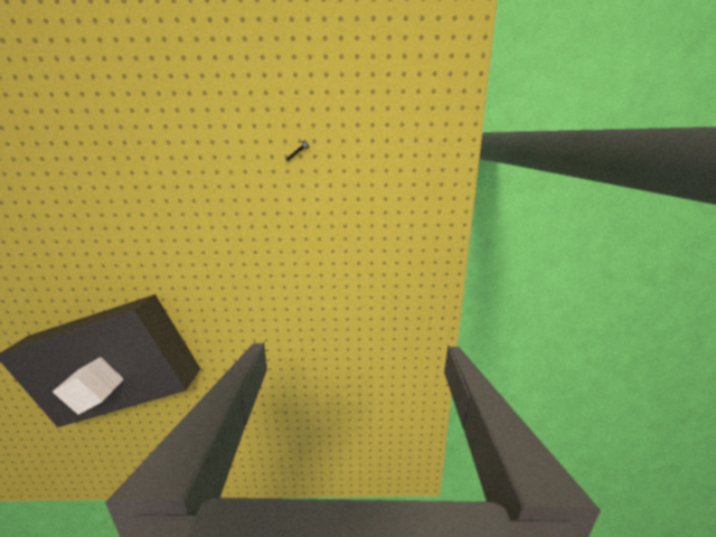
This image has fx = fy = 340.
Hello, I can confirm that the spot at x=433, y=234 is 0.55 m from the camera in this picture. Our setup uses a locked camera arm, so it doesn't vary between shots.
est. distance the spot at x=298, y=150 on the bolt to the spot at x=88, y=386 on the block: 0.479 m.
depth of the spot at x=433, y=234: 0.55 m.
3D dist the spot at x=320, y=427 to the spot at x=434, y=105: 0.627 m.
